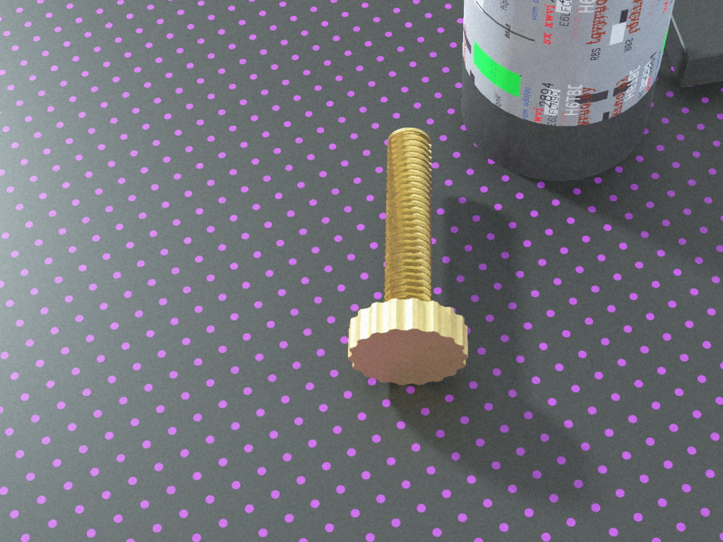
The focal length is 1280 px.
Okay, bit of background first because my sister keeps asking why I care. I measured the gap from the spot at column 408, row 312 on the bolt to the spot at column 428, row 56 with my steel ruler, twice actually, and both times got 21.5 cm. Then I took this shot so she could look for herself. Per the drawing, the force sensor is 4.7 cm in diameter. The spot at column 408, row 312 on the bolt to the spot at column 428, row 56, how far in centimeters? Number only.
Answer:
21.5
